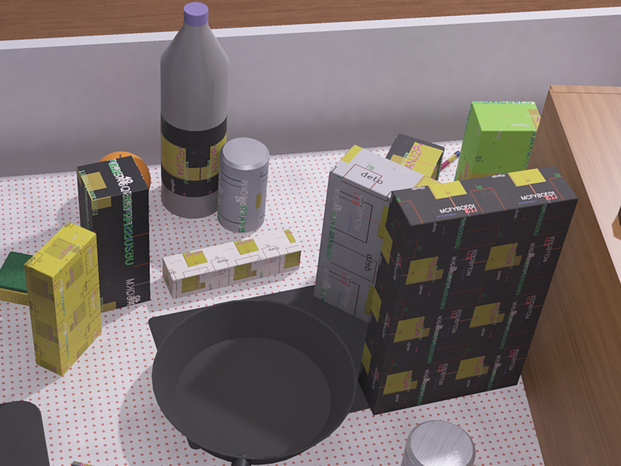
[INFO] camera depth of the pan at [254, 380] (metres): 1.38
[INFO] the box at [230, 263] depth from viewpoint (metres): 1.48
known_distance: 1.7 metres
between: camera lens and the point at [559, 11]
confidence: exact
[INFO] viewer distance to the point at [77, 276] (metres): 1.28
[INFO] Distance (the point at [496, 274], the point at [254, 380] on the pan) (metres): 0.33
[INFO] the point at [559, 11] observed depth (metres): 1.7
